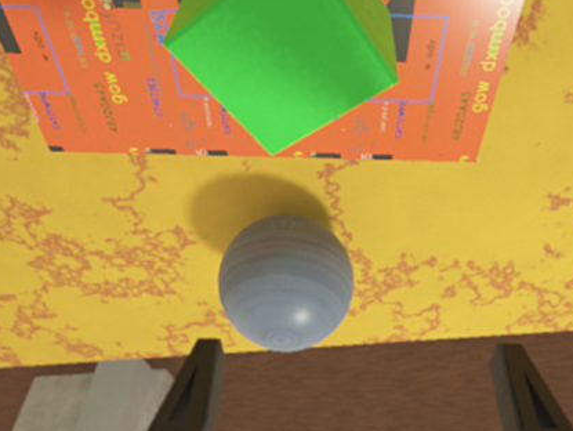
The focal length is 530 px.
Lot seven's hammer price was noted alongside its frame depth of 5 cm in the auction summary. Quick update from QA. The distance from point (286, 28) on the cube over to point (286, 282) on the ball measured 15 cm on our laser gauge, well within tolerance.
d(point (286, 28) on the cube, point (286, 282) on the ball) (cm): 15
